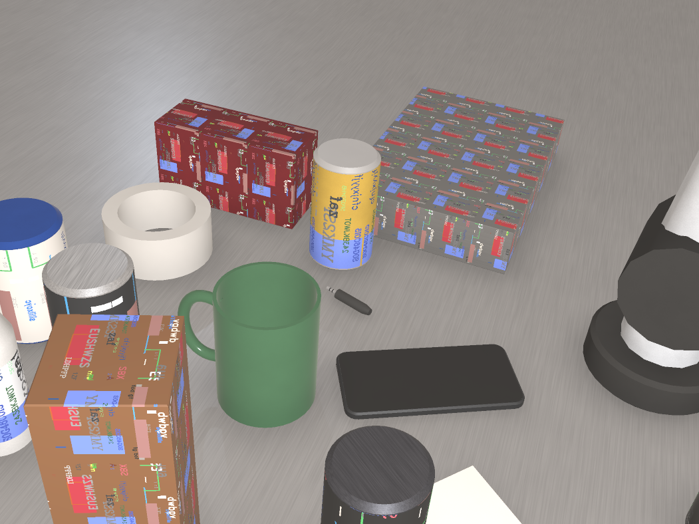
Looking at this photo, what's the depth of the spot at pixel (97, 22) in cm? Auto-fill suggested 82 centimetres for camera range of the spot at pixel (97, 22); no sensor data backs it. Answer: Approximately 131.6 cm.
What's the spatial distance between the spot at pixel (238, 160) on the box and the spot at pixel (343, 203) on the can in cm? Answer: That's roughly 14.7 cm.
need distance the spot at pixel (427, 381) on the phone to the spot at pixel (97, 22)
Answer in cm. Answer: My estimate is 93 cm.
